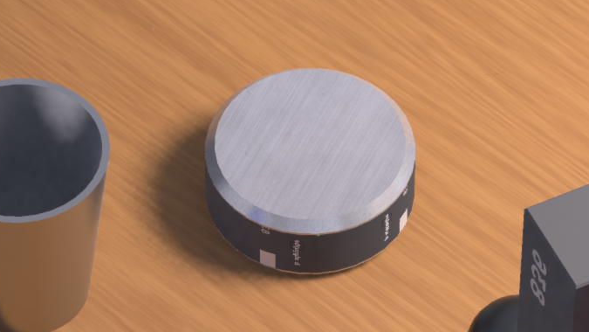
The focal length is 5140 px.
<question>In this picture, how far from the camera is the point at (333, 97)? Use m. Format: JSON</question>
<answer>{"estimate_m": 2.08}</answer>
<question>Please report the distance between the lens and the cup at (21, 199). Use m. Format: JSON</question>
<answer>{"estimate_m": 2.06}</answer>
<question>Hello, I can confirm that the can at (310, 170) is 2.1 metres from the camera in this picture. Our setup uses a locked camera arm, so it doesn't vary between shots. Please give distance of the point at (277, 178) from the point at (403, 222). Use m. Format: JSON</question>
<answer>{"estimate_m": 0.06}</answer>
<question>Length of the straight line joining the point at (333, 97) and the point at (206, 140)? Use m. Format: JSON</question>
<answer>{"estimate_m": 0.06}</answer>
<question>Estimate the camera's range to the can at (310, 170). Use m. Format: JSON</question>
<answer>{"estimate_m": 2.1}</answer>
